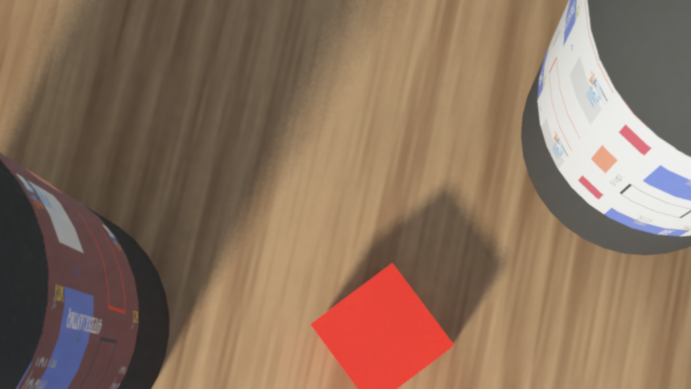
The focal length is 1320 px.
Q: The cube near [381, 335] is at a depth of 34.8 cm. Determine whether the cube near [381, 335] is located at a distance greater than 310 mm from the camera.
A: Yes.
